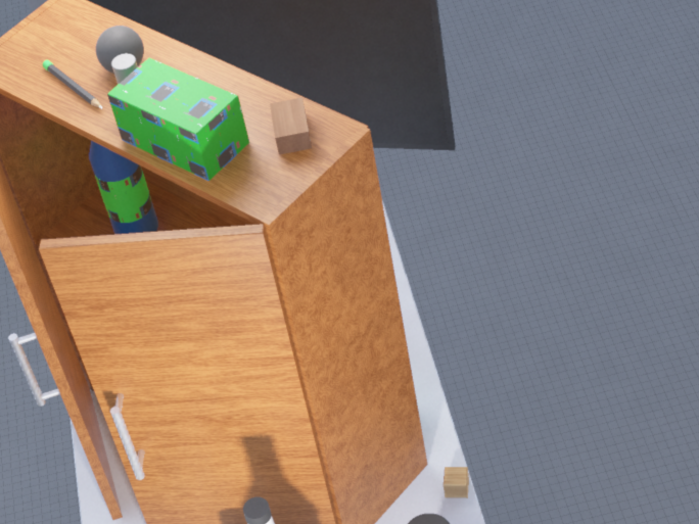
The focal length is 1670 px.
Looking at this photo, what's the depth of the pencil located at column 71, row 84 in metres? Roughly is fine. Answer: 1.9 m
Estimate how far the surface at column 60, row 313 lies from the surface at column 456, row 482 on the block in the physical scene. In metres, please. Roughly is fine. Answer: 0.6 m
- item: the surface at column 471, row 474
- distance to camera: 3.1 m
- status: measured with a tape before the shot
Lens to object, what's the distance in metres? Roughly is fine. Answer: 3.1 m
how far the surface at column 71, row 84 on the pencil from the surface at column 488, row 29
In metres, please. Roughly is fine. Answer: 2.2 m
